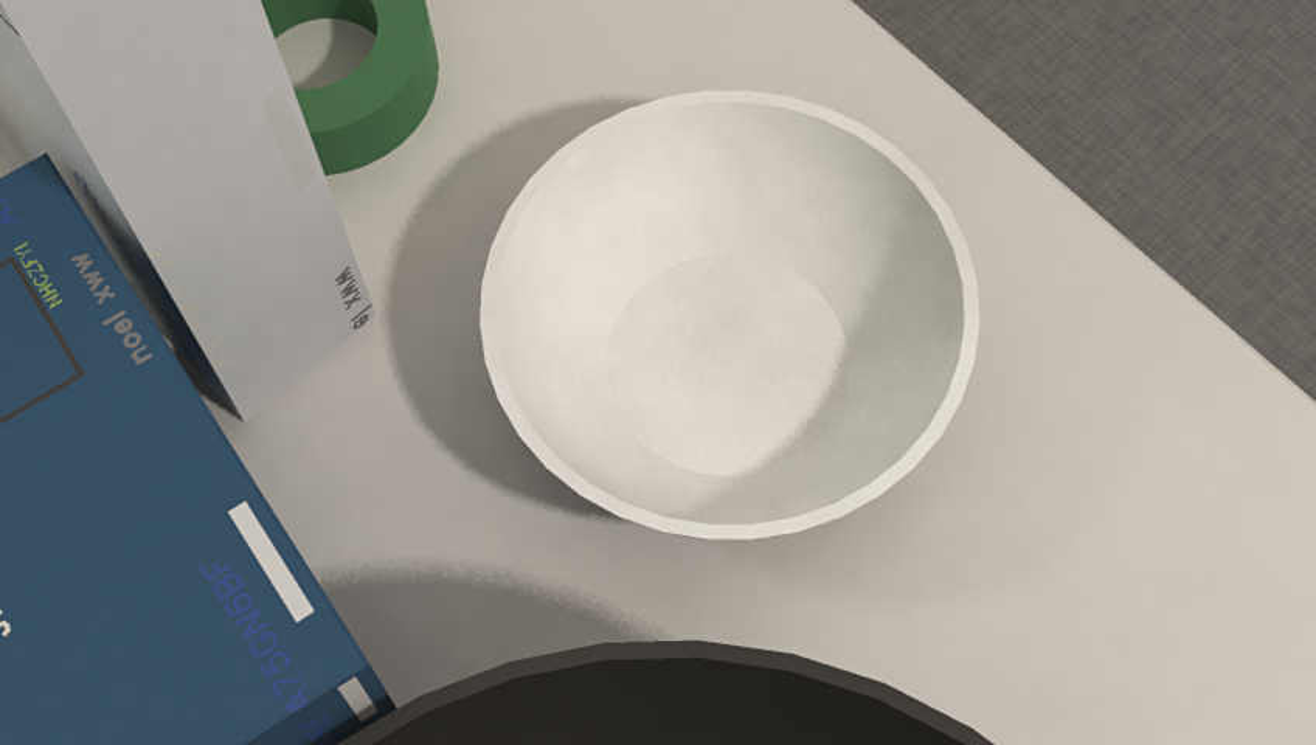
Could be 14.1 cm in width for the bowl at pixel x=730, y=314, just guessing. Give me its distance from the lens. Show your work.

True size ≈ 10.1 cm
Endpoints: (480, 315), (978, 315)
Apparent size = 978 - 480 = 498 px
Focal length ≈ 1920 px
Distance = focal length × true size / apparent size = 1920 × 10.1 / 498 = 38.9 cm
